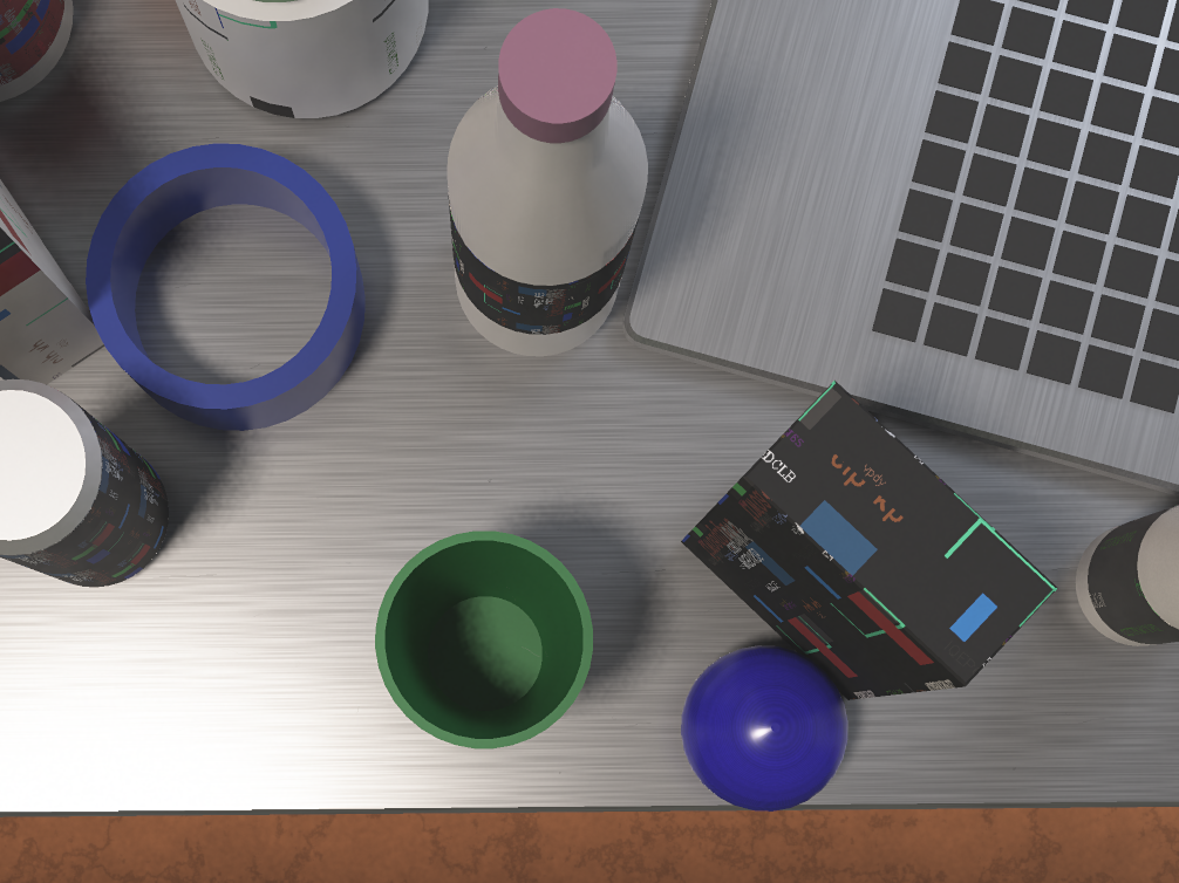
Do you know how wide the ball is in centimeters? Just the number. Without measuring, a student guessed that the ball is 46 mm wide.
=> 5.5
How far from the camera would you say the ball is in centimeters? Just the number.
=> 66.3
